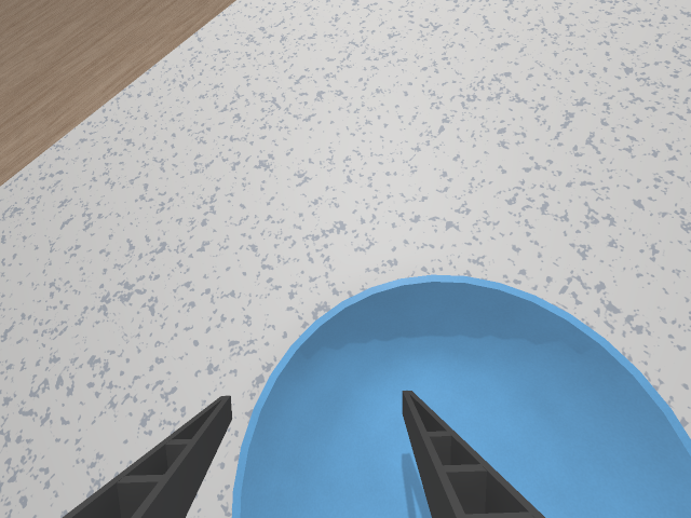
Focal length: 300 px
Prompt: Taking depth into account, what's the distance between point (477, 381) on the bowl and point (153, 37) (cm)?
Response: 235.7 cm

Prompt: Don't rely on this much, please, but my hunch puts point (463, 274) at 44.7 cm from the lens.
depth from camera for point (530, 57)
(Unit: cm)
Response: 21.8 cm

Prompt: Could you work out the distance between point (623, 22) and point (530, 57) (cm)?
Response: 7.4 cm

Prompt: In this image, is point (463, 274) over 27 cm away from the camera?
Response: Nope

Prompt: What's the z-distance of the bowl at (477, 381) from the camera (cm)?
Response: 14.1 cm

